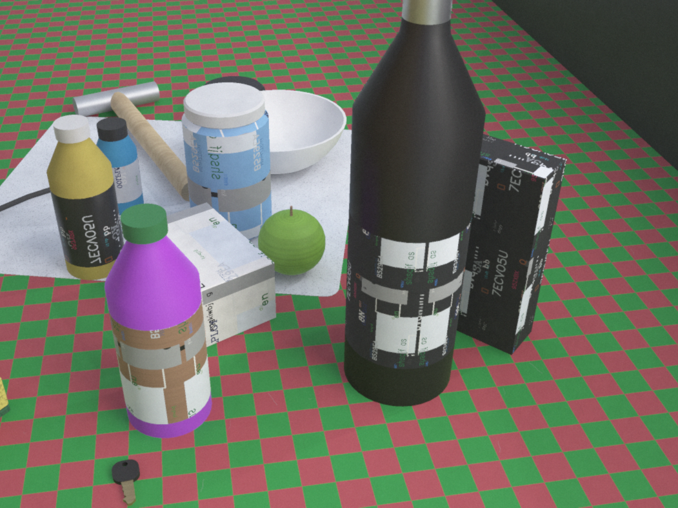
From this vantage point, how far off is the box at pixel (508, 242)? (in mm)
639 mm
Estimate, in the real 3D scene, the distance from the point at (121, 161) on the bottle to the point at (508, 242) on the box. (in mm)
409 mm
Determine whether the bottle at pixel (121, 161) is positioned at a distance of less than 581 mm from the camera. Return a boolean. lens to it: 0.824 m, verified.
False
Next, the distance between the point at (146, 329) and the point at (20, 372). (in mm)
181 mm
